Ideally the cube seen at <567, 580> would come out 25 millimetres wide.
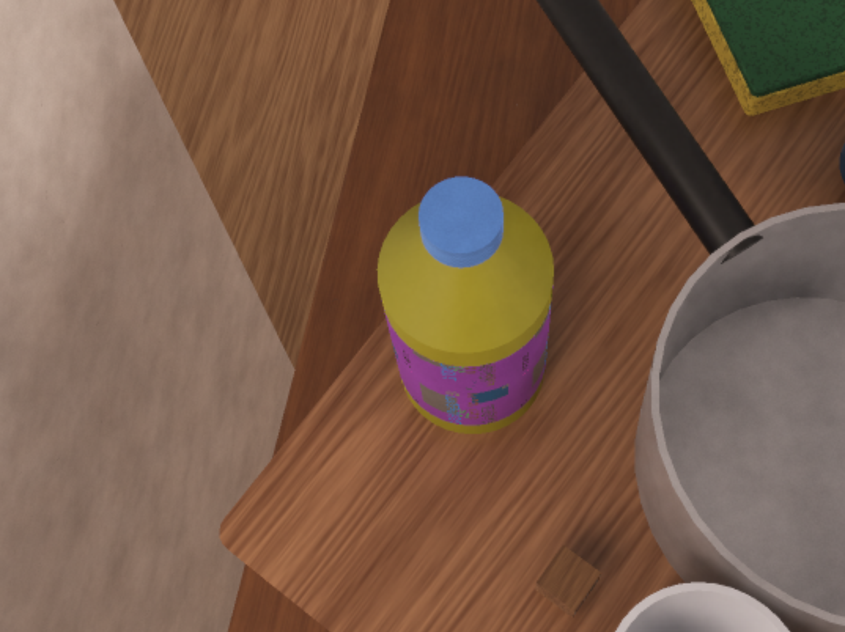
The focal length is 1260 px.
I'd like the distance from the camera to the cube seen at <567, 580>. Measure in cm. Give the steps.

True size ≈ 1.9 cm
Edges: (548, 567), (587, 594)
Size in pixels = sqrt((587 - 548)^2 + (594 - 567)^2) = 47 px
Depth = focal length * true size / size in pixels = 1260 * 1.9 / 47 = 50.9 cm
